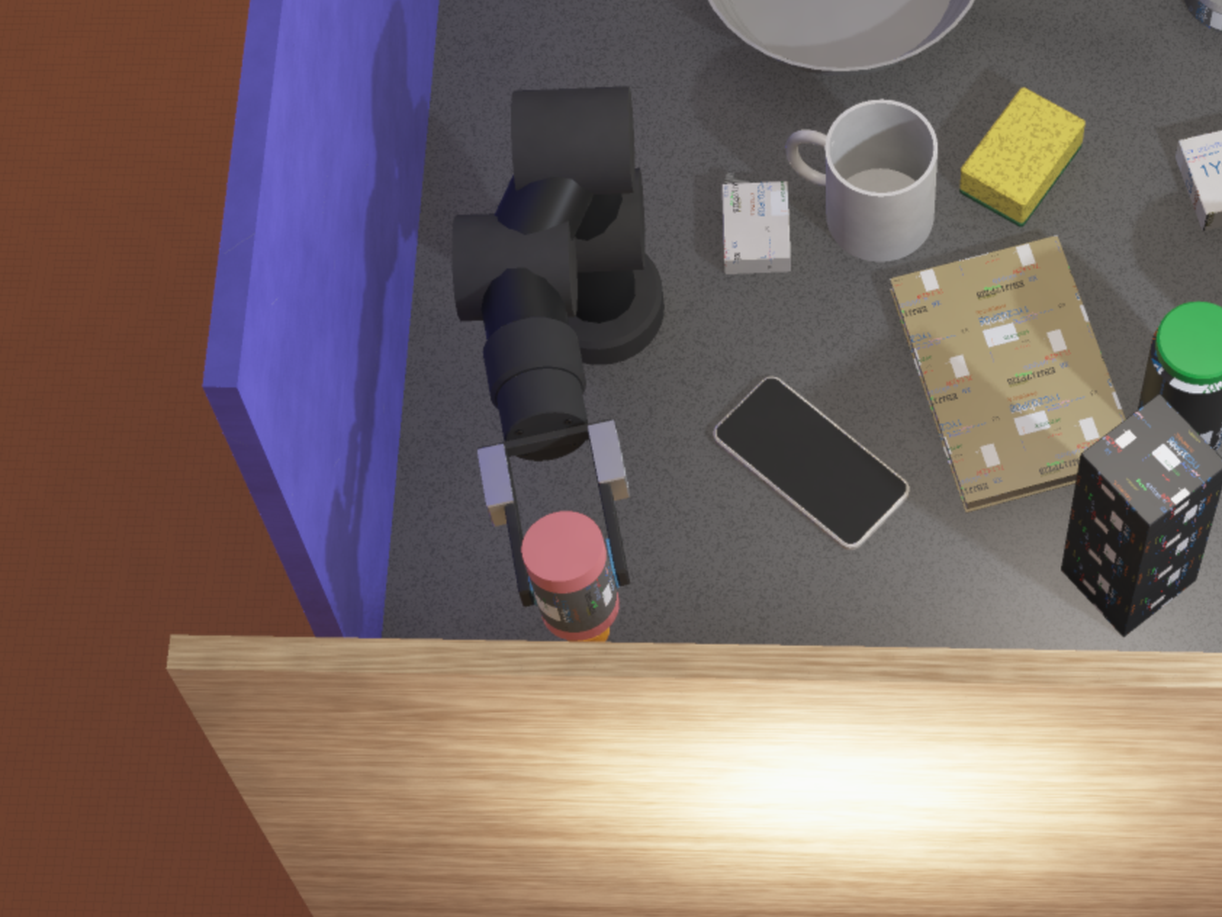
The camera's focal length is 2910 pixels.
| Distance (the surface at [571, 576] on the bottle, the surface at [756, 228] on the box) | 0.52m |
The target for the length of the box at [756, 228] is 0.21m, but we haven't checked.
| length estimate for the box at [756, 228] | 0.07m |
